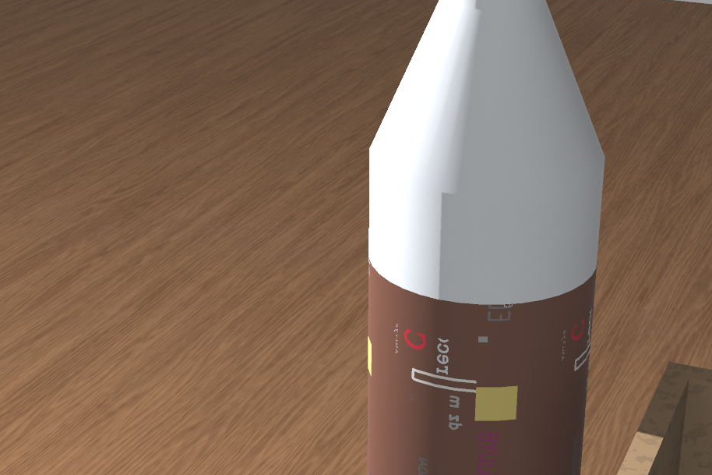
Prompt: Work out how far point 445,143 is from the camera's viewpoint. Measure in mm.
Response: 417

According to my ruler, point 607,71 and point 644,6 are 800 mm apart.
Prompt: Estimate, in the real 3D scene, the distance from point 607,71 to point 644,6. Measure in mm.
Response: 800

